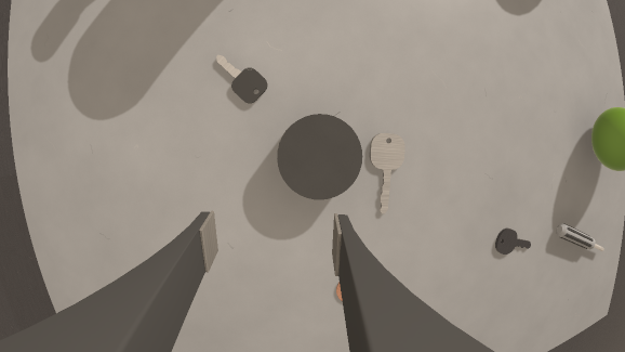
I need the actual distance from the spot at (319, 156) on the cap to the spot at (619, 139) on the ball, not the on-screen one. 10.9 inches
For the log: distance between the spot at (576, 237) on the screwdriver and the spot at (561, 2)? 9.4 inches
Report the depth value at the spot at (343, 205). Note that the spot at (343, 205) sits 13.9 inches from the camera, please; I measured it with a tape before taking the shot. 13.9 inches
